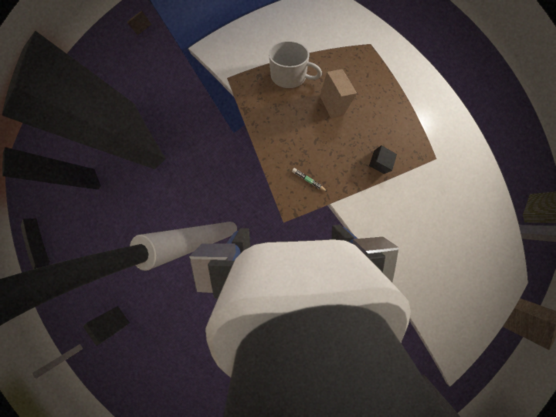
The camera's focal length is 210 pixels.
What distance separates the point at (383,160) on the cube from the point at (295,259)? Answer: ~40cm.
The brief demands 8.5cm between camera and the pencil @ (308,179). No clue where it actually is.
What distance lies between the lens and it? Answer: ~42.4cm.
